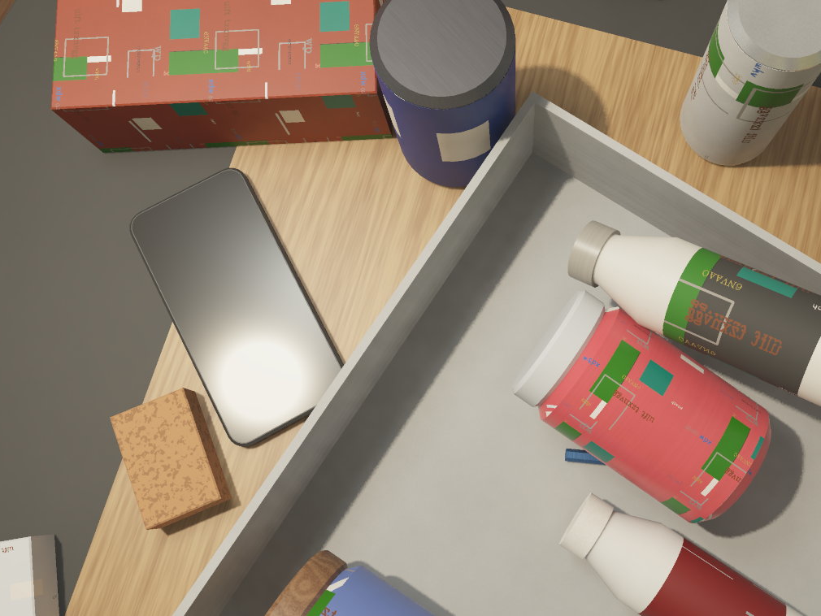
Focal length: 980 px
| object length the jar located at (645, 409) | 11.5 cm |
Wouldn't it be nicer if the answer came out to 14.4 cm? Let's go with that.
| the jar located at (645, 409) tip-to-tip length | 11.5 cm |
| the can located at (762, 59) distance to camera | 42.3 cm |
